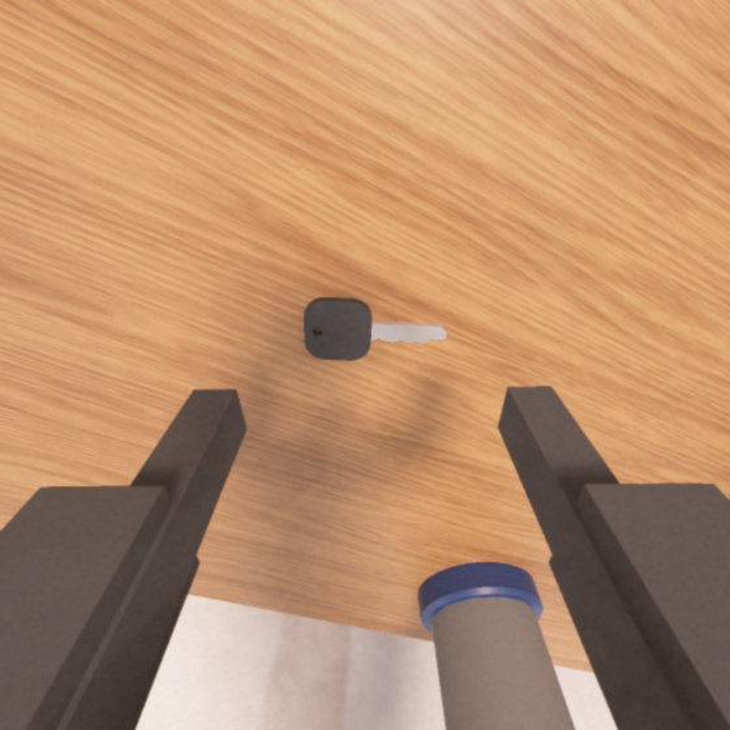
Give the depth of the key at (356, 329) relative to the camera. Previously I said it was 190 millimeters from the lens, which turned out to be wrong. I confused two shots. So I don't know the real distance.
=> The camera is separated from the key at (356, 329) by 149 millimeters.
